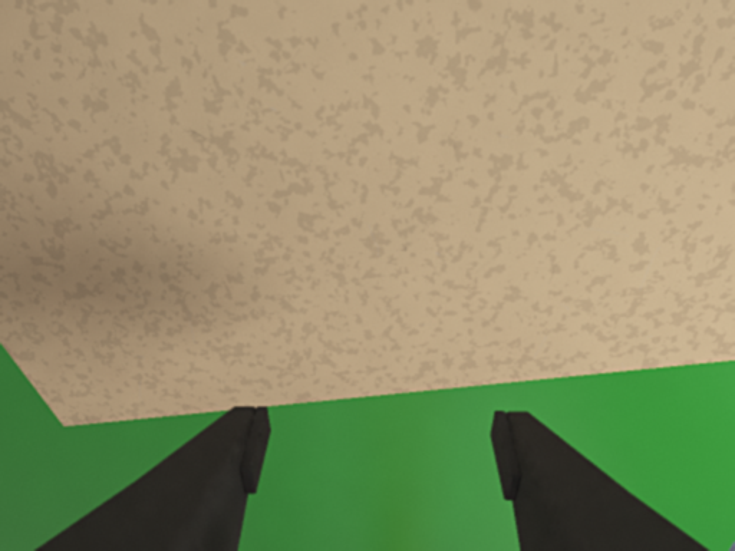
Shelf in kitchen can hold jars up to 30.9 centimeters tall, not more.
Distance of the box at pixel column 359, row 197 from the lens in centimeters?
13 centimeters
